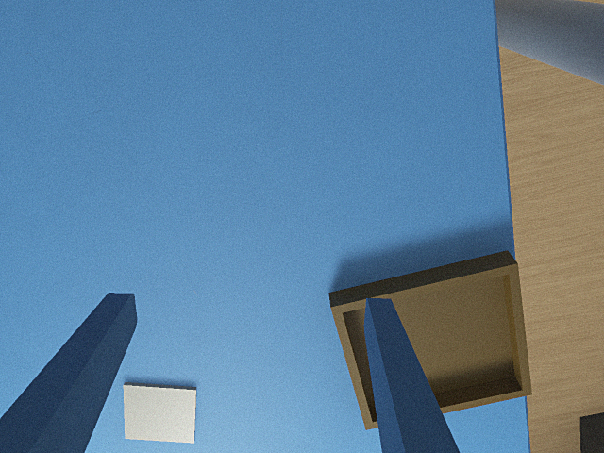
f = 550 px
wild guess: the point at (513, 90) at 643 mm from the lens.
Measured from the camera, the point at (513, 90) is 1236 mm away.
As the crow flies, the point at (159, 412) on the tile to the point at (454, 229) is 229 mm.
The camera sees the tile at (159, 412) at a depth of 376 mm.
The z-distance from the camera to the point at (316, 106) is 293 mm.
